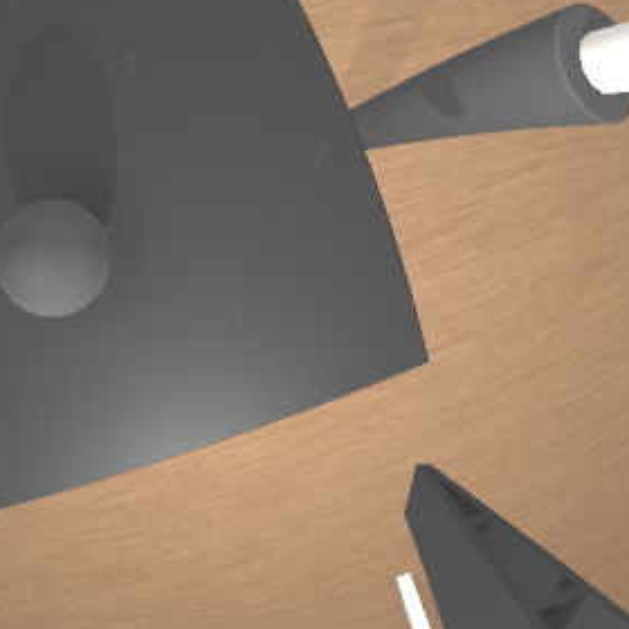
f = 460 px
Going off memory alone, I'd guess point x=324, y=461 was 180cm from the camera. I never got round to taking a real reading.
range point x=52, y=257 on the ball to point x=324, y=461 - 123.2cm.
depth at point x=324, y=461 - 132.6cm.
